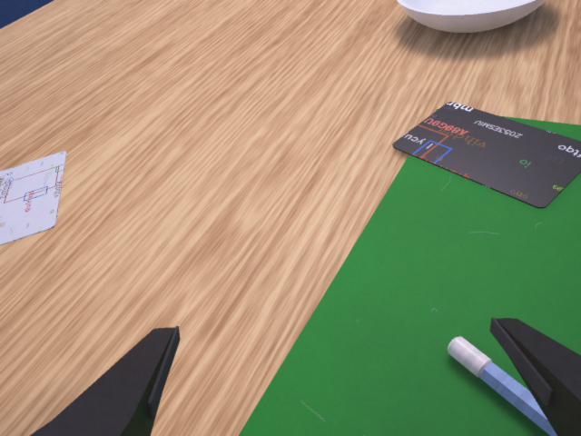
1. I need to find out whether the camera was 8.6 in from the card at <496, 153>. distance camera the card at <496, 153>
9.4 in
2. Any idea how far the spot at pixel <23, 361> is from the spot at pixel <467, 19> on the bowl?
12.7 in
